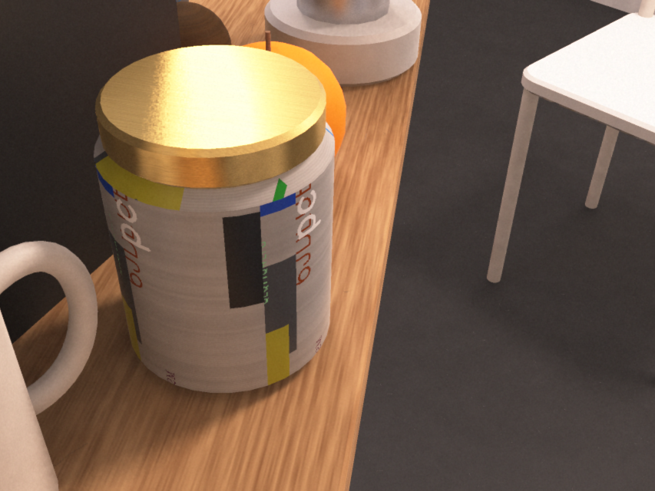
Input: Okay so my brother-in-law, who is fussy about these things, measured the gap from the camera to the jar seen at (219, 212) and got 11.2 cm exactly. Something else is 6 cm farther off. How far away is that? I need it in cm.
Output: 17.2 cm
